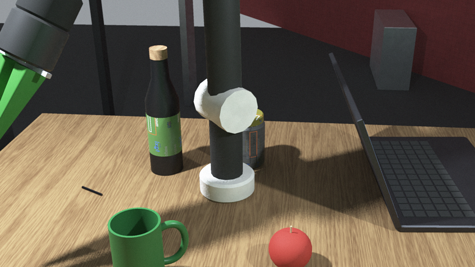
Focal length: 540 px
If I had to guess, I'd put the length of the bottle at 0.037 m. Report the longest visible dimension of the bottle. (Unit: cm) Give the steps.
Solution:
Distance: about 94.9 cm
Edges: (158, 45), (167, 175)
Span in pixels = sqrt((167 - 158)^2 + (175 - 45)^2) = 130 px
True span = distance * span in pixels / focal length = 94.9 * 130 / 540 = 22.8 cm
